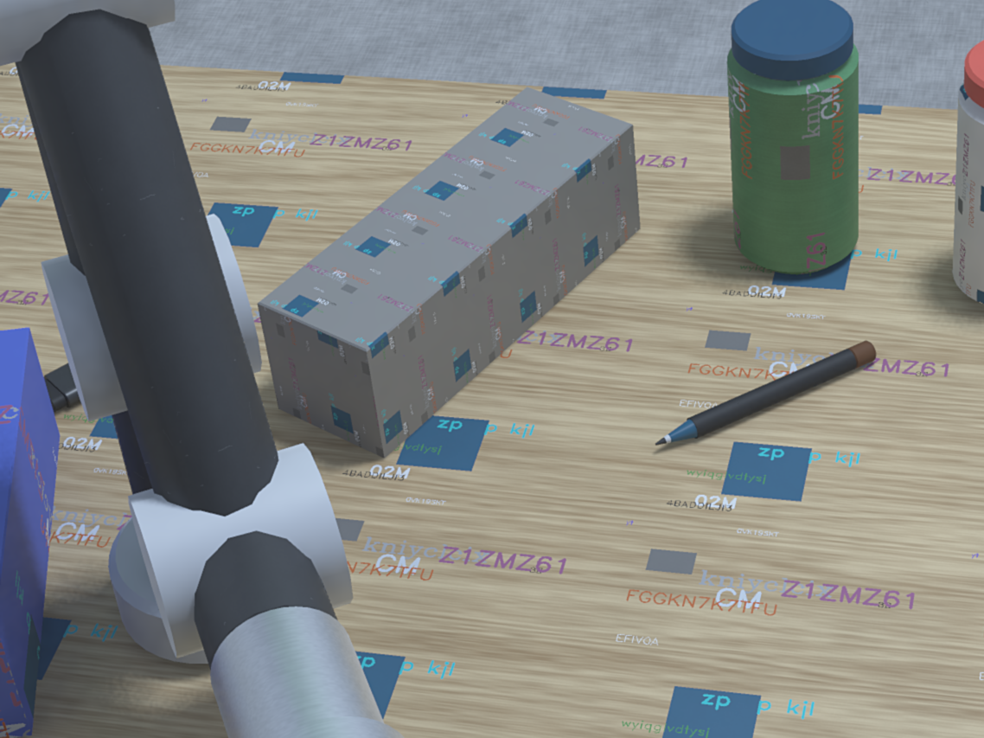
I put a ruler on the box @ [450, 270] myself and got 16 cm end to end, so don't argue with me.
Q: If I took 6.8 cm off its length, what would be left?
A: 9.2 cm
